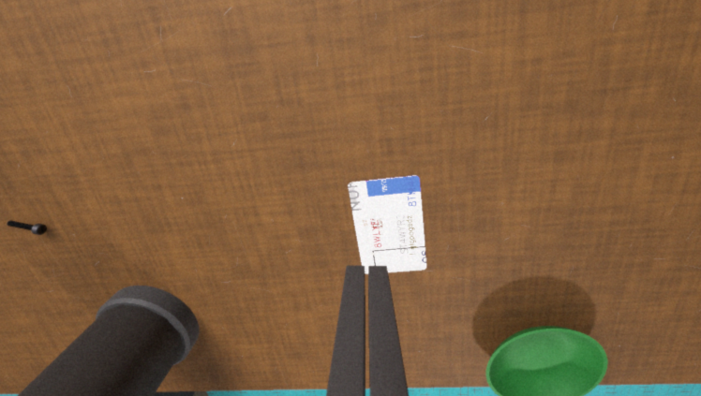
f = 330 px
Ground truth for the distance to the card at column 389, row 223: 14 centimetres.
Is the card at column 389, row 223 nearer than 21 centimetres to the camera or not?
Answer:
yes
